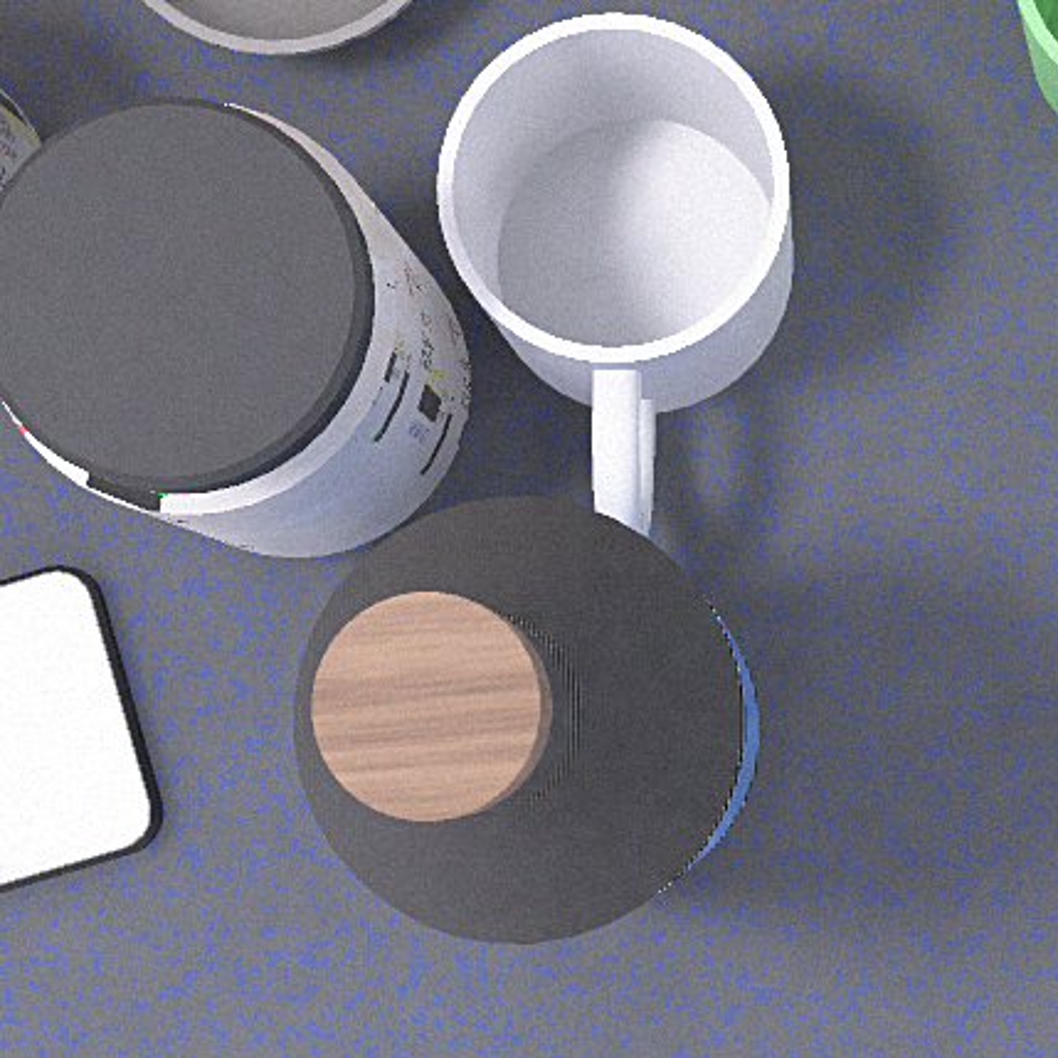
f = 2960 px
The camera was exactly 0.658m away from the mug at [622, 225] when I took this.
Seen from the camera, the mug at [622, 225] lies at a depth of 0.658m.
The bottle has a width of 0.071m.
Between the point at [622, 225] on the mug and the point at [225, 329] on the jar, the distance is 0.153m.
